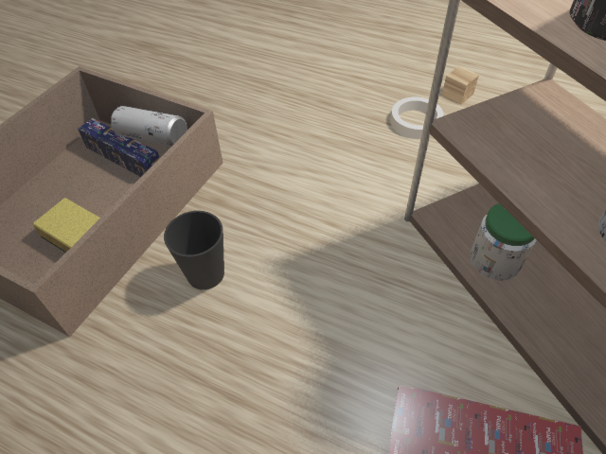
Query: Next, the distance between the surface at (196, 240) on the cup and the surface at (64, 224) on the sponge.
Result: The distance from the surface at (196, 240) on the cup to the surface at (64, 224) on the sponge is 22.2 centimetres.
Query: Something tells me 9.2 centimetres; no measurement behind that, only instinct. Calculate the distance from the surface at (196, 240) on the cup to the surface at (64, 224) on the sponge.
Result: The surface at (196, 240) on the cup and the surface at (64, 224) on the sponge are 22.2 centimetres apart.
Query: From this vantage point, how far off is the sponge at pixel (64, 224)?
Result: The distance between the lens and the sponge at pixel (64, 224) is 81.8 centimetres.
